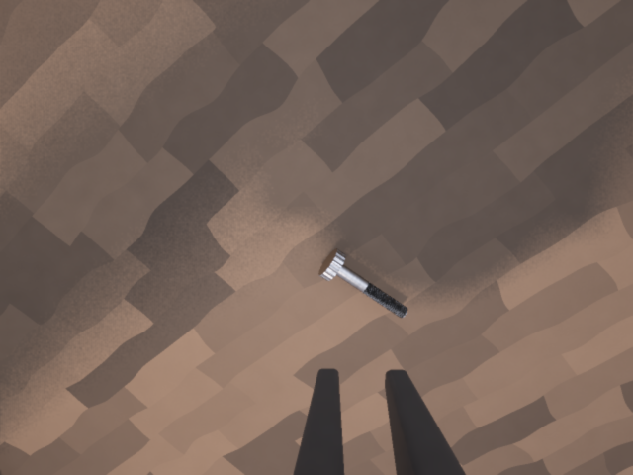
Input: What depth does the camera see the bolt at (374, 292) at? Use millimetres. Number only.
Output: 155
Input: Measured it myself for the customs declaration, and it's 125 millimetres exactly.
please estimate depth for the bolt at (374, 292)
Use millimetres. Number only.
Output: 125
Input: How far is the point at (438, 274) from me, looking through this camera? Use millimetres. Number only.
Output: 129
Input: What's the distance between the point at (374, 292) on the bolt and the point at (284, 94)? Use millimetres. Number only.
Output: 62
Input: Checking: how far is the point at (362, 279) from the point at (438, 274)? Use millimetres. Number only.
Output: 24
